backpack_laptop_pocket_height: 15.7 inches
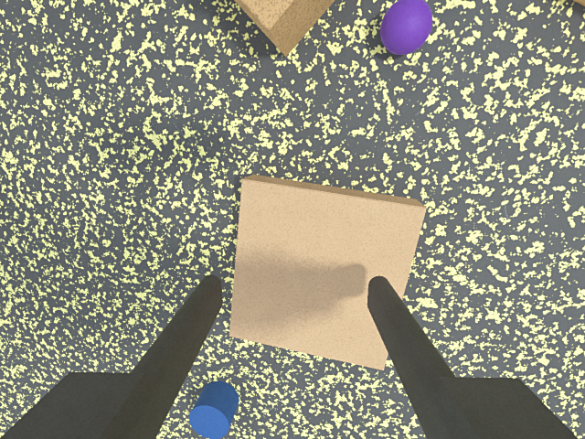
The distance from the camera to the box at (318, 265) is 7.1 inches.
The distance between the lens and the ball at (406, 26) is 5.6 inches.
